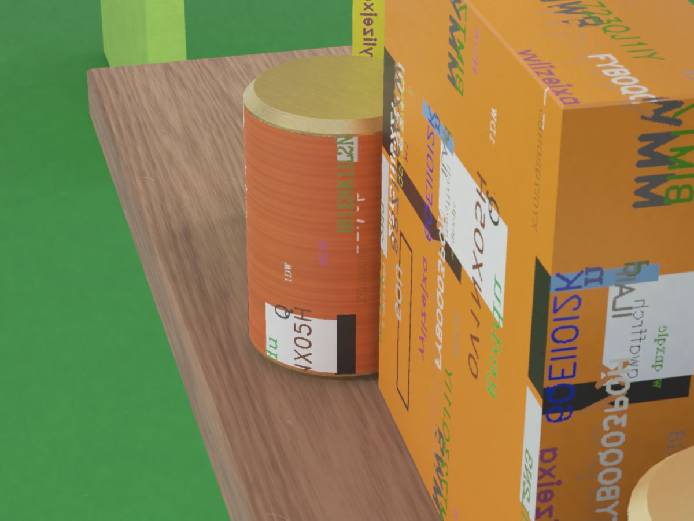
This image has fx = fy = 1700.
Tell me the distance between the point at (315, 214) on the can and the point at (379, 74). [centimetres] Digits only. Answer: 6.4
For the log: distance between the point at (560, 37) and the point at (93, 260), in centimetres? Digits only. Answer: 203.8
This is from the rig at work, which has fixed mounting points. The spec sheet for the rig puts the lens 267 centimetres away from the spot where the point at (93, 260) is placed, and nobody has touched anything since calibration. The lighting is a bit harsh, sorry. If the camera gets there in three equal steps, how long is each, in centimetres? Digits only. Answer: 89
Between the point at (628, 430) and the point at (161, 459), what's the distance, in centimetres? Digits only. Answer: 171.1
